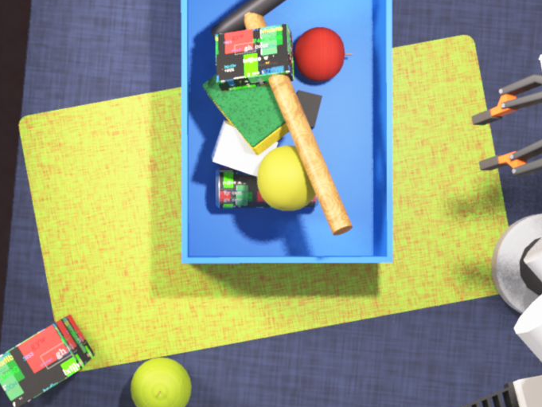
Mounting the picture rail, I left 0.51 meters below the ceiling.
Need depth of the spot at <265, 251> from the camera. The spot at <265, 251> has a depth from the camera of 1.55 meters.
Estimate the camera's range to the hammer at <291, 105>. The z-distance from the camera to the hammer at <291, 105> is 1.4 meters.
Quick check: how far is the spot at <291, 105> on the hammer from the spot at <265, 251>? The segment joining the spot at <291, 105> on the hammer and the spot at <265, 251> has a length of 0.24 meters.
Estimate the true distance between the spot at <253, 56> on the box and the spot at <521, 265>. A straight line from the spot at <253, 56> on the box to the spot at <521, 265> would be 0.44 meters long.
